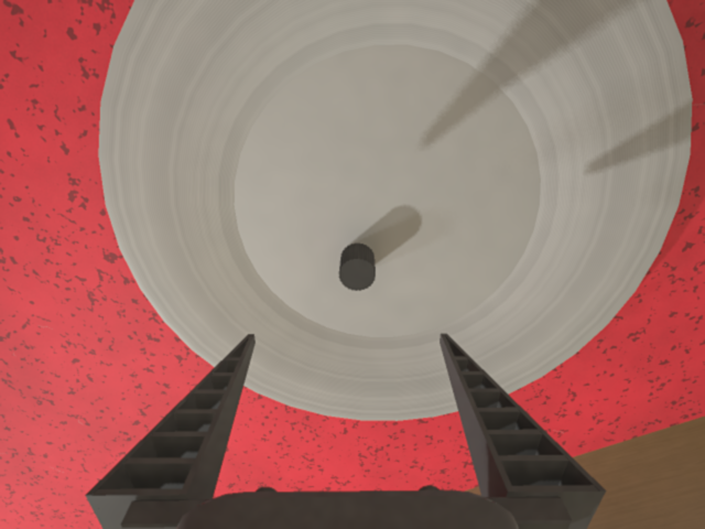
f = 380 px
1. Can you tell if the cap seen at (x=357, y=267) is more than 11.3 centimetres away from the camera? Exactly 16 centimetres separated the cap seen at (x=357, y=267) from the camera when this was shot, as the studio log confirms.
Yep
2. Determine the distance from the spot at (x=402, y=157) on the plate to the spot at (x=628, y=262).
10.7 centimetres
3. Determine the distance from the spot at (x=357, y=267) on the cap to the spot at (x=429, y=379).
8.1 centimetres
